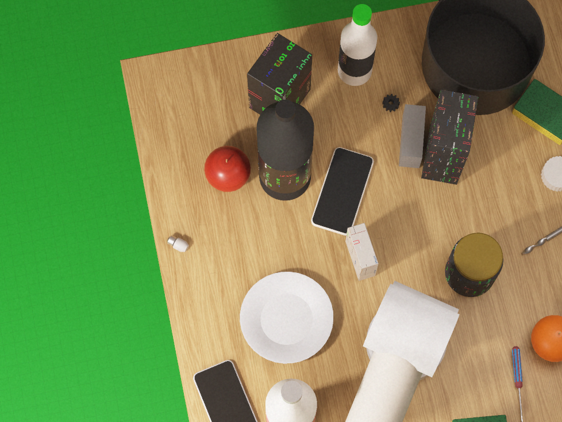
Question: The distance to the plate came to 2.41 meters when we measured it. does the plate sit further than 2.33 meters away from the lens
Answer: yes

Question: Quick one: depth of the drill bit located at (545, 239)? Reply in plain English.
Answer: It's 2.48 meters away.

